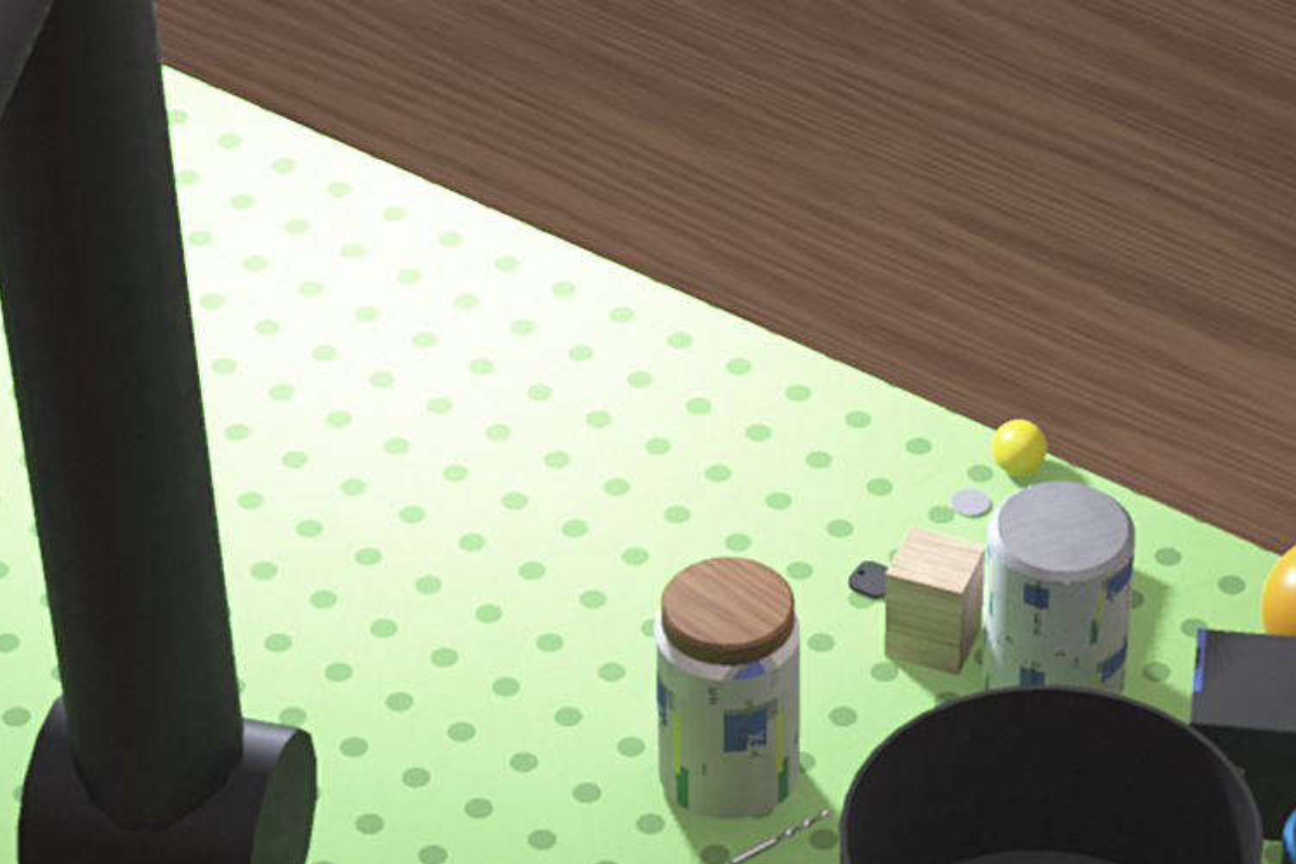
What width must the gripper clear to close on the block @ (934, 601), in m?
0.05

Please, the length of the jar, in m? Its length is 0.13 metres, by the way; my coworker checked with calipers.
0.13

